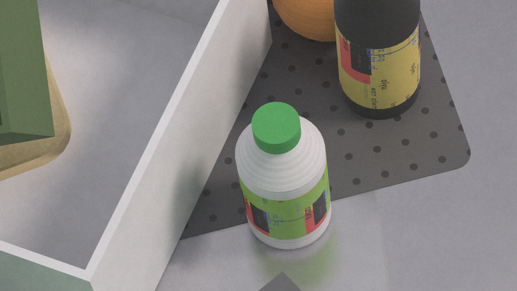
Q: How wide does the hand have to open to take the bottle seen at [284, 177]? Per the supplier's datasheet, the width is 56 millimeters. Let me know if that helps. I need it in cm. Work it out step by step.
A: Real size ~ 5.6 cm (from the question)
So the width is 5.6 cm.
